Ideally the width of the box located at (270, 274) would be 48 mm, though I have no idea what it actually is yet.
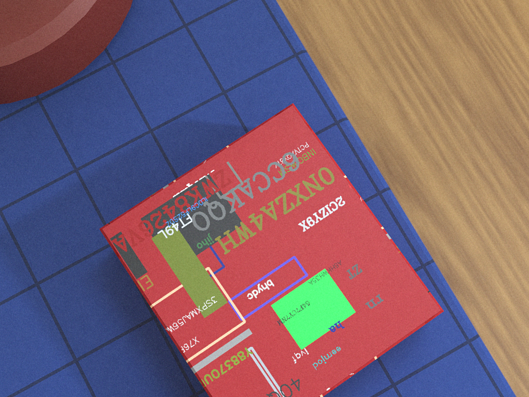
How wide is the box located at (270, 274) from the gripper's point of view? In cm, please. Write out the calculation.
Distance from the camera ~ 24.0 cm
Opposite edges: (172, 339), (369, 210)
Size in pixels = sqrt((369 - 172)**2 + (339 - 210)**2) = 235 px
Focal length ~ 780 px
True size = distance from the camera * size in pixels / focal length = 24.0 * 235 / 780 = 7.2 cm
